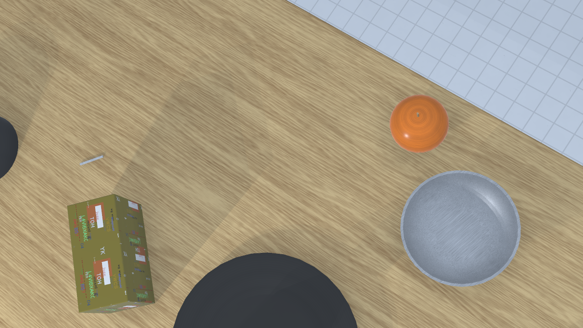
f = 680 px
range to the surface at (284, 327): 81.4 centimeters
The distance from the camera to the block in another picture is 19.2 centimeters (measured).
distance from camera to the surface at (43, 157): 94.4 centimeters
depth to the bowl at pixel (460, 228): 79.6 centimeters
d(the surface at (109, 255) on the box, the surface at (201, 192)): 14.4 centimeters
